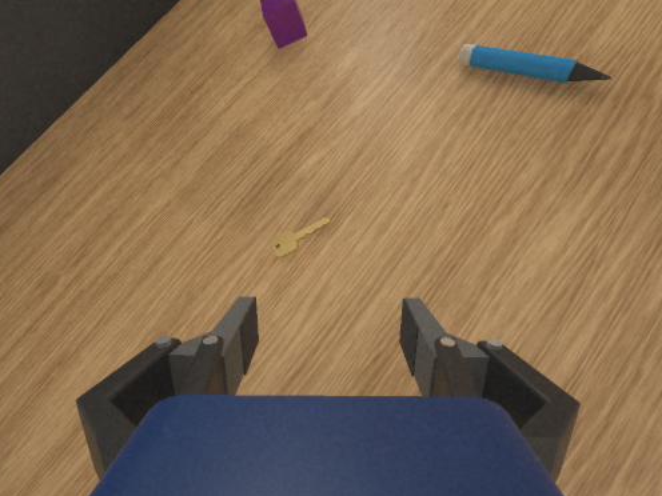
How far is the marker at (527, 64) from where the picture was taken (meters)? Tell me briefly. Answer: 0.23 m.
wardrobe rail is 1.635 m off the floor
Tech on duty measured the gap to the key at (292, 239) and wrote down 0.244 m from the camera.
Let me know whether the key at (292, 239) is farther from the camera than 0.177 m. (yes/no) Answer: yes
